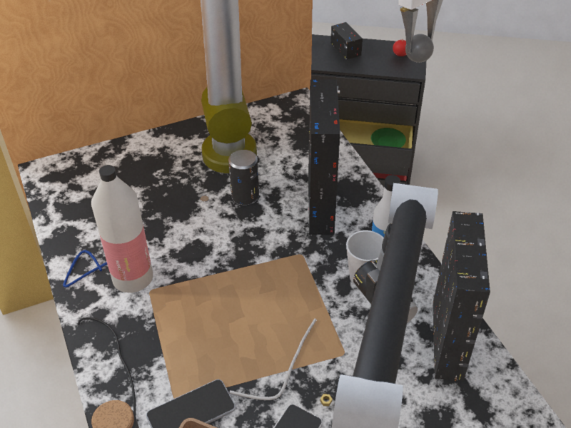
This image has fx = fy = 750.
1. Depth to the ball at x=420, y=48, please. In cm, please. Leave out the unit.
174.8
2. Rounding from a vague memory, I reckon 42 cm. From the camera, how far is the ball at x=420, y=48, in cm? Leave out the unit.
174.8
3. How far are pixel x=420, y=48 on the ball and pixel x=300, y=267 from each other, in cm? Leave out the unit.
58.9
